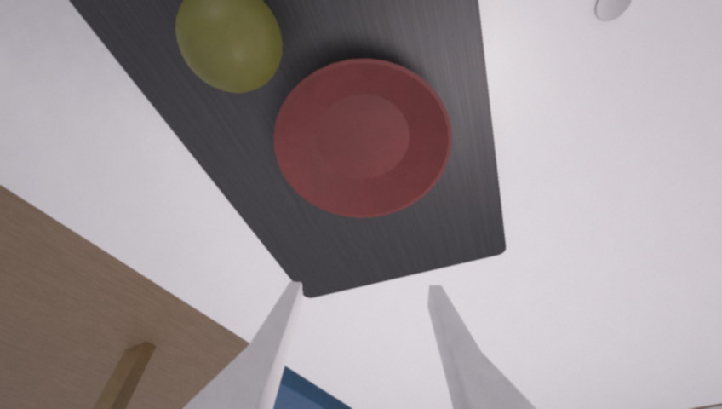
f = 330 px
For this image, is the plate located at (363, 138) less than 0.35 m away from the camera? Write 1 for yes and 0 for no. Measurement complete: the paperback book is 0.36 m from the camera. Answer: 1
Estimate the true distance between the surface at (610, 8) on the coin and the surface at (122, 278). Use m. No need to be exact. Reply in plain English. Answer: About 2.21 m, straight-line.
